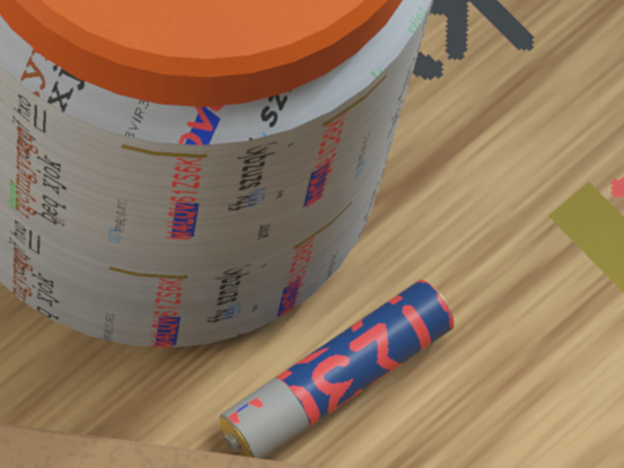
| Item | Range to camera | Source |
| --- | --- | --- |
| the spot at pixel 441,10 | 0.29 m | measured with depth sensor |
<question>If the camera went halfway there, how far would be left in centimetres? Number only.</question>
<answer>14.5</answer>
